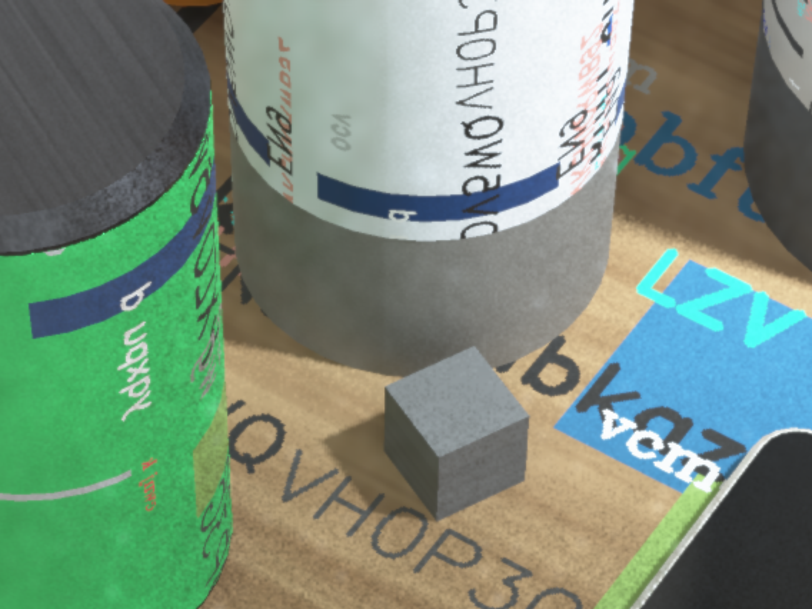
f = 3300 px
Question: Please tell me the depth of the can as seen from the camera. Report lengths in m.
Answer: That's 0.52m.

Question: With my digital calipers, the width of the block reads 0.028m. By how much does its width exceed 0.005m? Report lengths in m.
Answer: That would be 0.023m.

